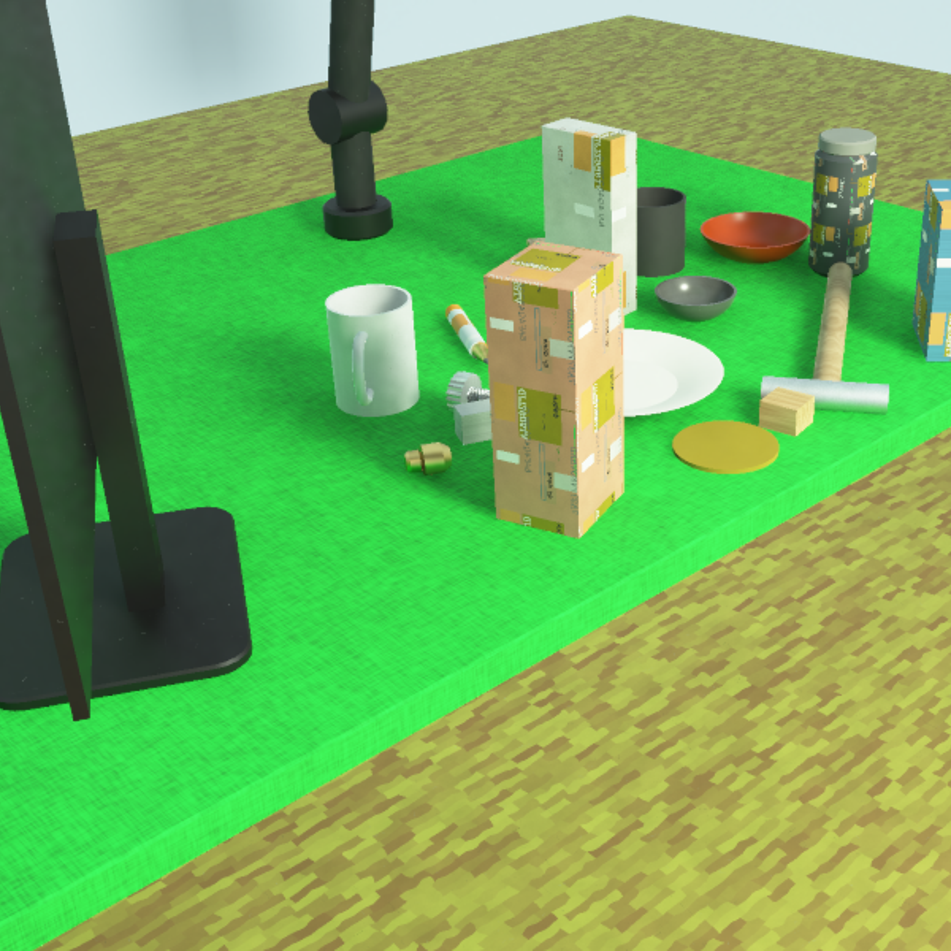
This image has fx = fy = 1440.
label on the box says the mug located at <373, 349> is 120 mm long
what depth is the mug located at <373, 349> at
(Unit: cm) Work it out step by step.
True size = 12.0 cm, as given
Endpoints: (367, 286), (378, 416)
Size in the image = sqrt((378 - 367)^2 + (416 - 286)^2) = 130 px
Depth = focal length * true size / size in the image = 1440 * 12.0 / 130 = 132.9 cm
